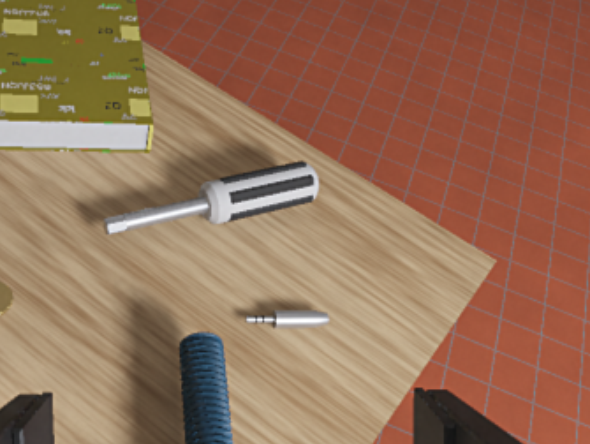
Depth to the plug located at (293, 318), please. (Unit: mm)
It's about 362 mm away.
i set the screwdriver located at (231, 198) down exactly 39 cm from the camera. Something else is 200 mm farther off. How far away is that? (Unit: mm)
That would be 590 mm.
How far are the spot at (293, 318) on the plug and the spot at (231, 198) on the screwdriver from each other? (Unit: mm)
I get 72 mm.
